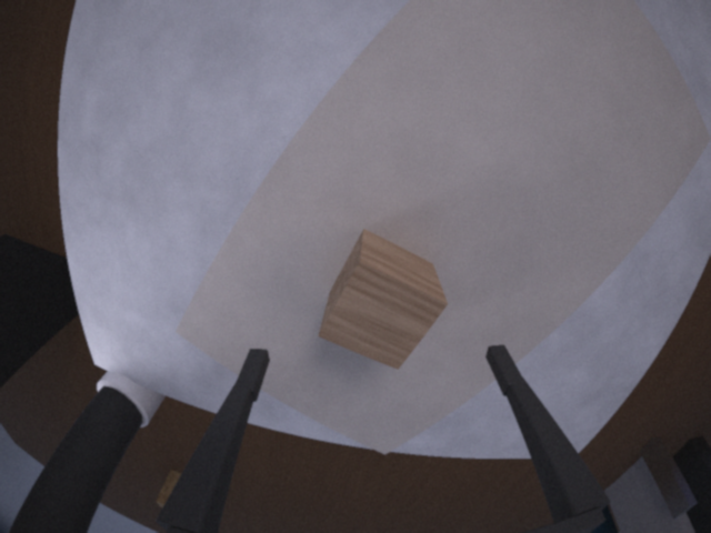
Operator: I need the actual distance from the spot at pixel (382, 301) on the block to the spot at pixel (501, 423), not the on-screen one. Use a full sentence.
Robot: The spot at pixel (382, 301) on the block and the spot at pixel (501, 423) are 261 mm apart.
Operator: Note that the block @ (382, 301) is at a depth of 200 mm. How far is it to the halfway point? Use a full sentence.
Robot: It works out to 100 mm.
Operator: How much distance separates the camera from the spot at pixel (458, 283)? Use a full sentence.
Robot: The camera depth at the spot at pixel (458, 283) is 260 mm.
